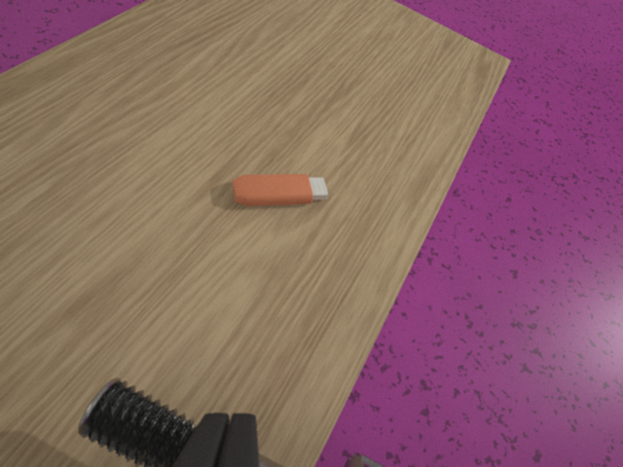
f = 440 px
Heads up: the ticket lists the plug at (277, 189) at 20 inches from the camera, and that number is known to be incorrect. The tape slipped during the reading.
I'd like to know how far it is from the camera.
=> Its depth is about 9 inches.
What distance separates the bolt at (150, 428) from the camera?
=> It's 5.3 inches away.
